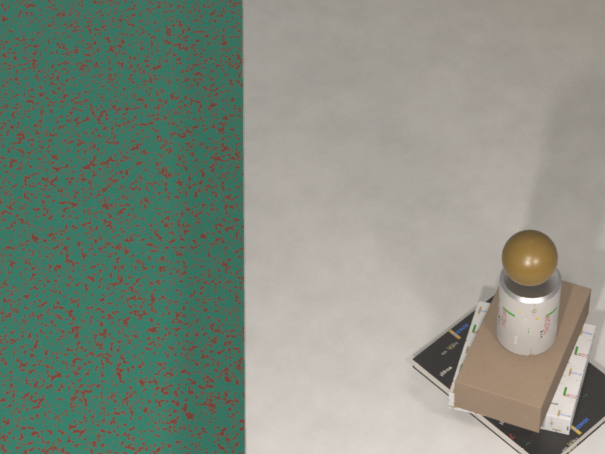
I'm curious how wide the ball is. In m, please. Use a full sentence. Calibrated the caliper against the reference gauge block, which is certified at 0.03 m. The width across the ball works out to 0.06 m.
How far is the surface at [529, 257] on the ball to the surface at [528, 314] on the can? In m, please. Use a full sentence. From the surface at [529, 257] on the ball to the surface at [528, 314] on the can it is 0.09 m.
